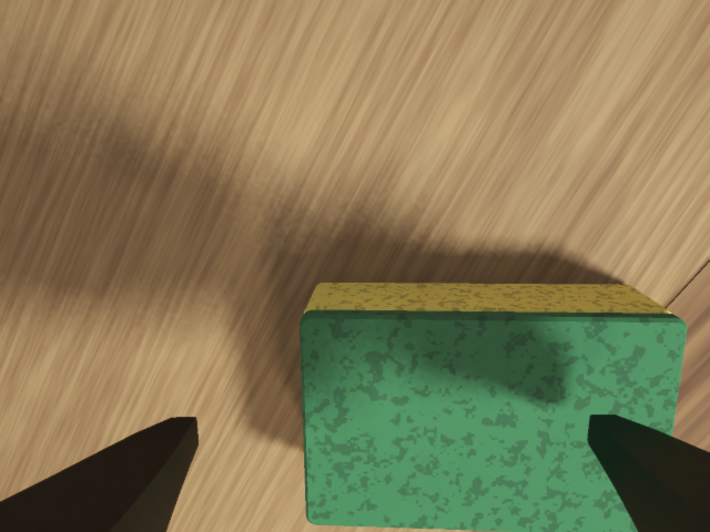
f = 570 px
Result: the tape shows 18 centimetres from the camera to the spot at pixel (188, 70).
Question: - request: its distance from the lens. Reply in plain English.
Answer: The depth is 18 centimetres.

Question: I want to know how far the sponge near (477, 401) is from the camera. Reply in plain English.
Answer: 16.2 centimetres.

